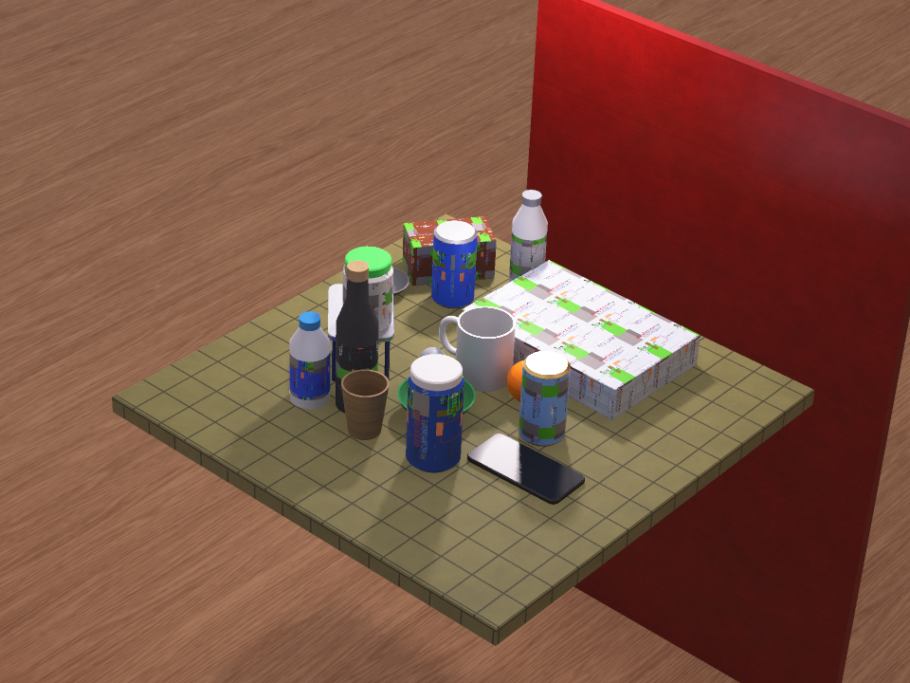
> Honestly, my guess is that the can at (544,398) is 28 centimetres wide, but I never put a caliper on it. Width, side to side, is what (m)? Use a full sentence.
The physical width of the can at (544,398) comes out to 0.06 m.
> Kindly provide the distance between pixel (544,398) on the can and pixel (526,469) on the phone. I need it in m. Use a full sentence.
Pixel (544,398) on the can and pixel (526,469) on the phone are 0.1 m apart.
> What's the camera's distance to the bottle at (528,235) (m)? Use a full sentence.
The bottle at (528,235) sits 3.24 m from the camera.
